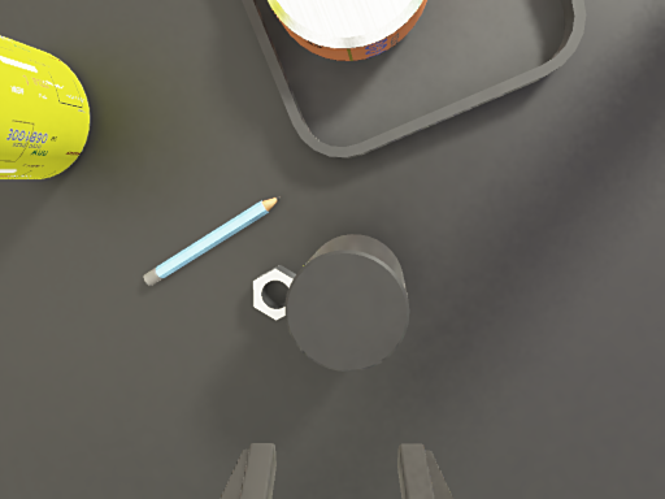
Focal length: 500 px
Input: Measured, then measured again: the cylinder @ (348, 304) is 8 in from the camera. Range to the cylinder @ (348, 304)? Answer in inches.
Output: 8
